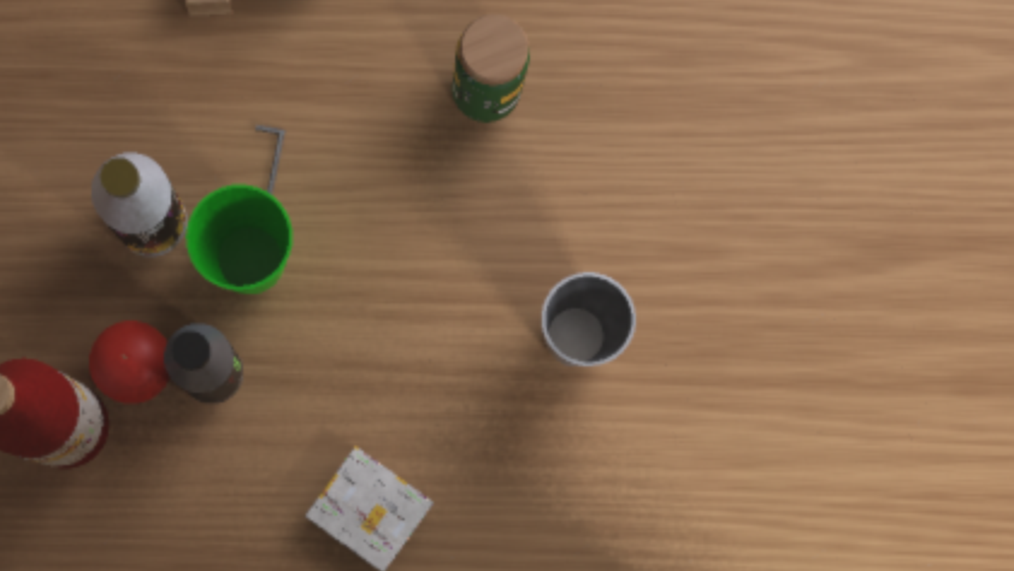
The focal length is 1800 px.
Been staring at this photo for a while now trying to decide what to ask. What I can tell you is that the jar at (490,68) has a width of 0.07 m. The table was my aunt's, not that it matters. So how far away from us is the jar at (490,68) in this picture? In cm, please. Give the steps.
Physical span = 7.0 cm, as given
Endpoints: (454, 68), (526, 68)
Span in pixels = 526 - 454 = 72 px
Depth = focal length * physical span / span in pixels = 1800 * 7.0 / 72 = 175.0 cm
